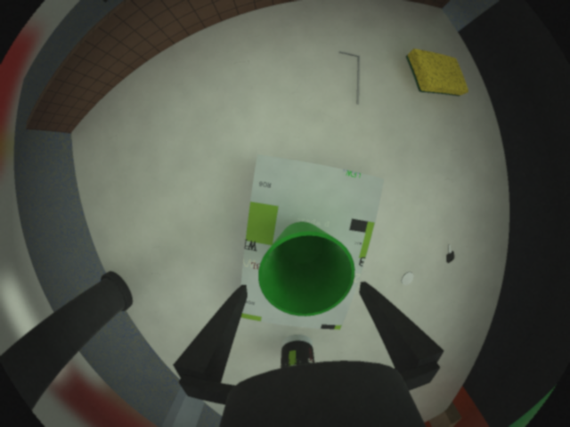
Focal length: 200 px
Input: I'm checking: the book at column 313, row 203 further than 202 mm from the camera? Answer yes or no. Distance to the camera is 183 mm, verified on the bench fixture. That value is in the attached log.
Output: no
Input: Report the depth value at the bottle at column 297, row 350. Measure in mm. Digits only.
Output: 206
